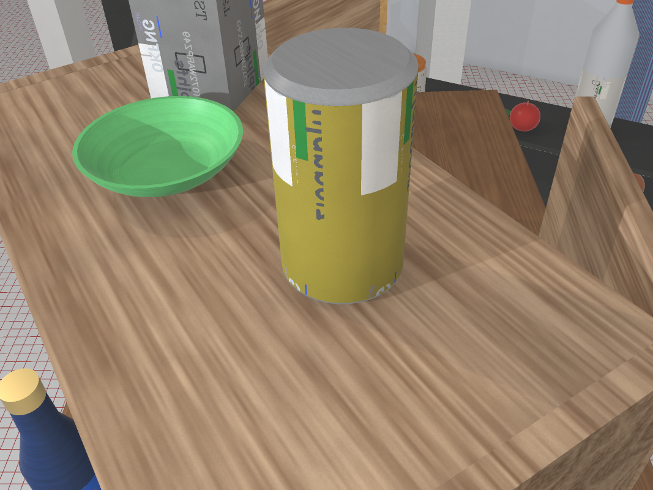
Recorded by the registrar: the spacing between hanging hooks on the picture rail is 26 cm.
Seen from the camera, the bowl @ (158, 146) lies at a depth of 44 cm.
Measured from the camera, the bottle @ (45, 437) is 49 cm away.
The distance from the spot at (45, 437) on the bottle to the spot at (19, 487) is 130 cm.
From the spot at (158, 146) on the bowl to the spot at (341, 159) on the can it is 22 cm.
